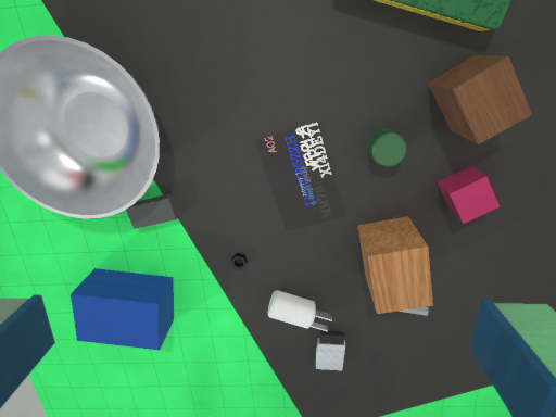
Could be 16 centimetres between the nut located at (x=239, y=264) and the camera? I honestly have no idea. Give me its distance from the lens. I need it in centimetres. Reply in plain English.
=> Measured from the camera, the nut located at (x=239, y=264) is 35.3 centimetres away.
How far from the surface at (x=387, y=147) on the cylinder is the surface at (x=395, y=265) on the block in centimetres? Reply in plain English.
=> Measured point to point, the surface at (x=395, y=265) on the block and the surface at (x=387, y=147) on the cylinder are 9 centimetres apart.
